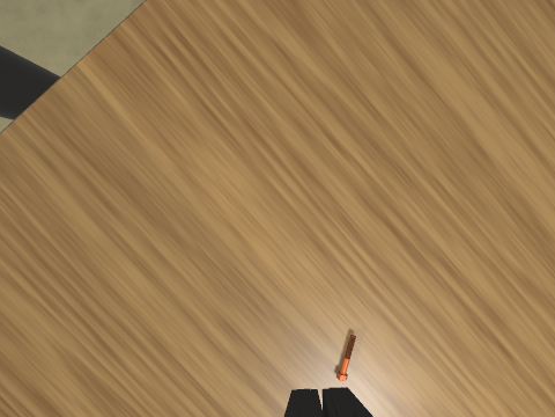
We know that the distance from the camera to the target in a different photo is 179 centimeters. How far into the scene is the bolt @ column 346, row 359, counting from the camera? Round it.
39 centimeters
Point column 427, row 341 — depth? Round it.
40 centimeters
